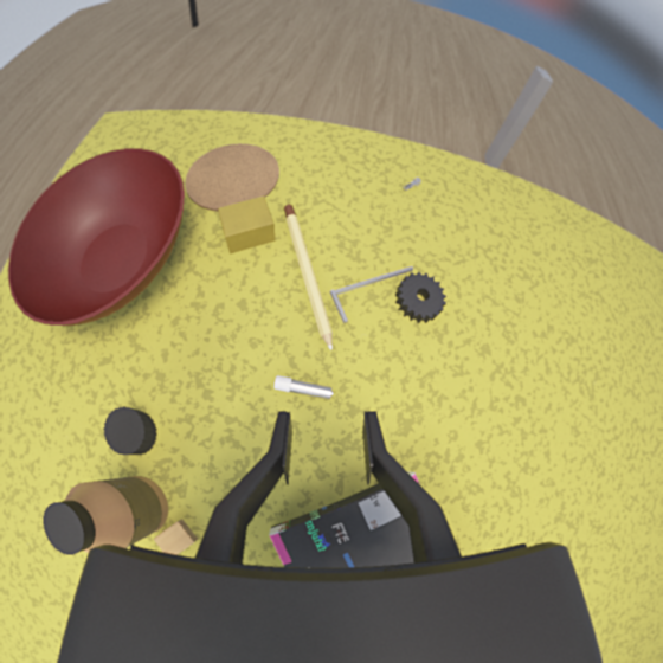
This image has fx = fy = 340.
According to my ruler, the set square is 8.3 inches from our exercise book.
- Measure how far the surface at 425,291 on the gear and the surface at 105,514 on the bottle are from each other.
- 11.6 inches.
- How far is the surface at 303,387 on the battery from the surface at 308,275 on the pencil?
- 3.8 inches.
